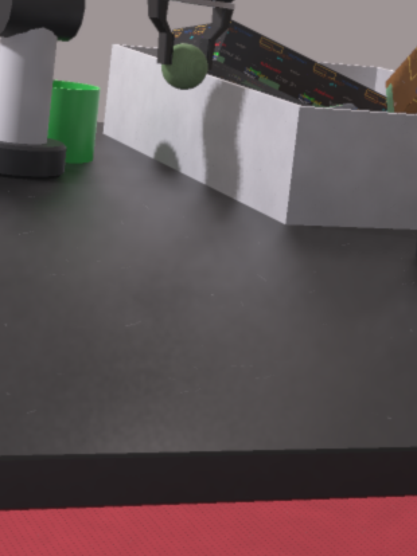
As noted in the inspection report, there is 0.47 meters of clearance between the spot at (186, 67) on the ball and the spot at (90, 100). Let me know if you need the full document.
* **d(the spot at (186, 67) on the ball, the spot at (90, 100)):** 0.47 meters.
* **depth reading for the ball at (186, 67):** 1.61 meters.
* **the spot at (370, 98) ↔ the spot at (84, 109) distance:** 0.4 meters.
